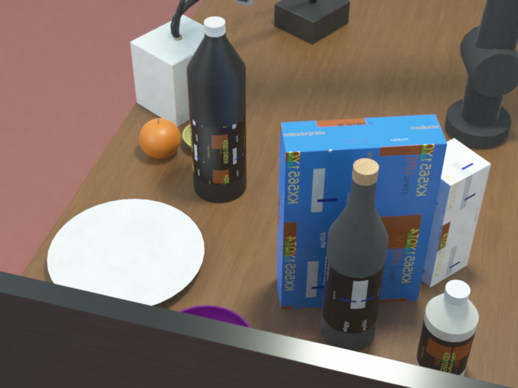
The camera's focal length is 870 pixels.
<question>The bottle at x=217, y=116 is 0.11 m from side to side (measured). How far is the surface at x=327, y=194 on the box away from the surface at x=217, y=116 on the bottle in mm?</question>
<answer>349</answer>
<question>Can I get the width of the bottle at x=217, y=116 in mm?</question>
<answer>110</answer>
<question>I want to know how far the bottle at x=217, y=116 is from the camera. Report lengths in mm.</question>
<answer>1688</answer>
